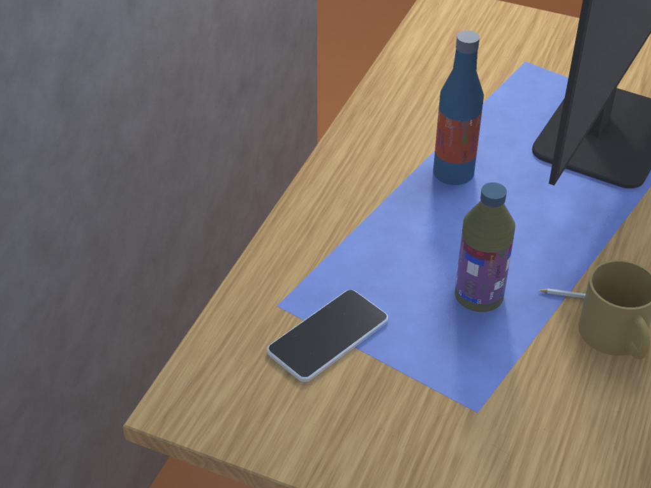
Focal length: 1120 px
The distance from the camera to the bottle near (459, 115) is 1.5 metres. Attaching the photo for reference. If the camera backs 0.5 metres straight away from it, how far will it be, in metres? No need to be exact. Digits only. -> 2
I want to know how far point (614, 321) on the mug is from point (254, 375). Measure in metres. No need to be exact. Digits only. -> 0.4
